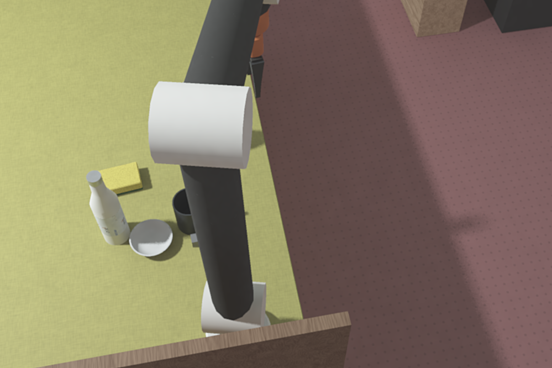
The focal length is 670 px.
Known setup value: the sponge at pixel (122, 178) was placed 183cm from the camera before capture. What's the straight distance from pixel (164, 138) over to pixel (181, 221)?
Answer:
around 84cm
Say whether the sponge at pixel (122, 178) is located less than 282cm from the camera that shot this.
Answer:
yes
